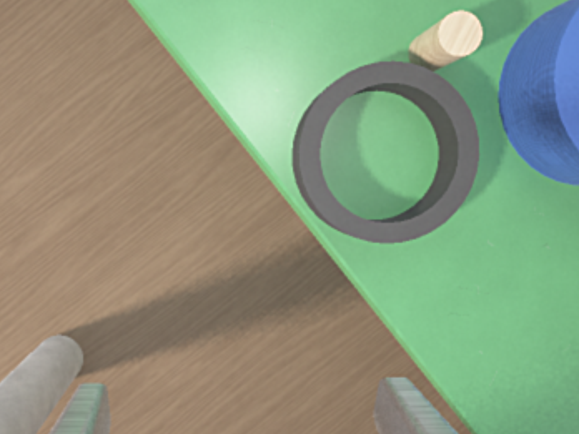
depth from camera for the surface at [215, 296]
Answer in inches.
I'd estimate 36.8in.

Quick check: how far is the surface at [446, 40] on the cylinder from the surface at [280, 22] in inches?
Straight line: 3.6in.

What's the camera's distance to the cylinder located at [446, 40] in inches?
10.6in or so.

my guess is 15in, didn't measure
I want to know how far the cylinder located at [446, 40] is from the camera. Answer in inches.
It's about 10.6in away.

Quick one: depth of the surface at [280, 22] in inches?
Roughly 11.5in.

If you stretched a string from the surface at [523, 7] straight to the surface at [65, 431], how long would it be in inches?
About 13in.

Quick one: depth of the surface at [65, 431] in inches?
3.6in.

